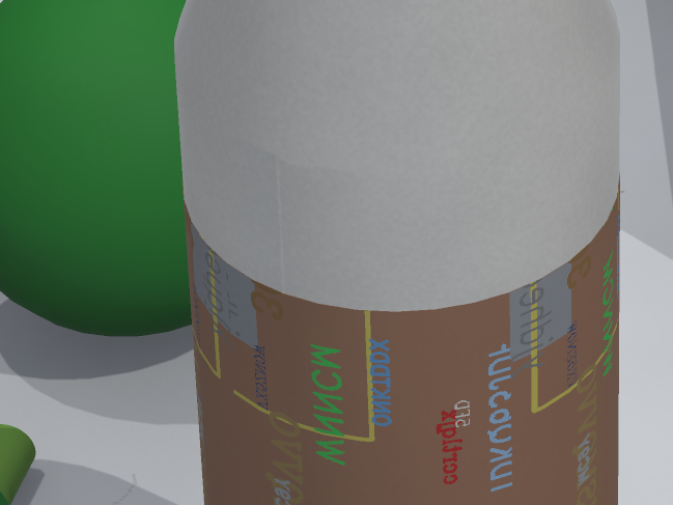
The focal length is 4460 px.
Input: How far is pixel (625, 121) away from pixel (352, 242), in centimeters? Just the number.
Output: 23.9
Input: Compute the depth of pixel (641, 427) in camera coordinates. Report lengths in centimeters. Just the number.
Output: 74.8
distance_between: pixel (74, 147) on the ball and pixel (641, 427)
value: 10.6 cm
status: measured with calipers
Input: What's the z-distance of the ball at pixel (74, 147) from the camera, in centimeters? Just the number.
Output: 72.6
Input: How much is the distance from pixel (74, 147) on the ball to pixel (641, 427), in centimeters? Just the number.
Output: 10.6
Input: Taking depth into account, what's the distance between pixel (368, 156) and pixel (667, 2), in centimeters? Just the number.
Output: 27.8
